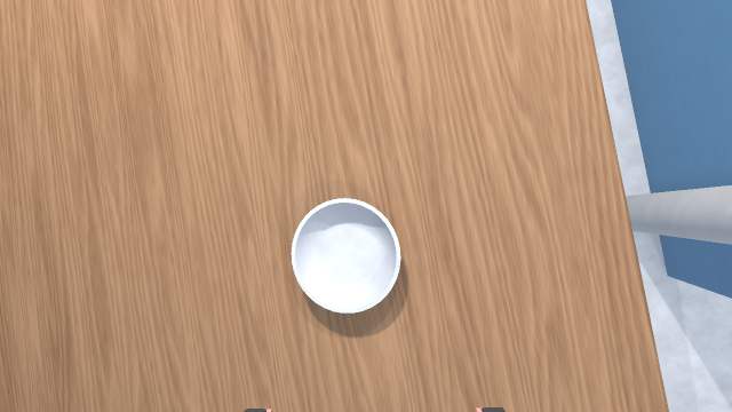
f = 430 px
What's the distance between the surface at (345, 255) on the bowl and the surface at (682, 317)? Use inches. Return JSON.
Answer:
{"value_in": 43.4}
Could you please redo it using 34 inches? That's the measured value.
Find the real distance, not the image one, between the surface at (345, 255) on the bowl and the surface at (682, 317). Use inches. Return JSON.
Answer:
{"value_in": 34}
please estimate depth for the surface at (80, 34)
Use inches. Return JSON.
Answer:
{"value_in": 12.1}
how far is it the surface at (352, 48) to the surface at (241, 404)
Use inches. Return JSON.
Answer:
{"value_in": 9.1}
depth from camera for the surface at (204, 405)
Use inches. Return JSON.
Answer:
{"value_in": 10.9}
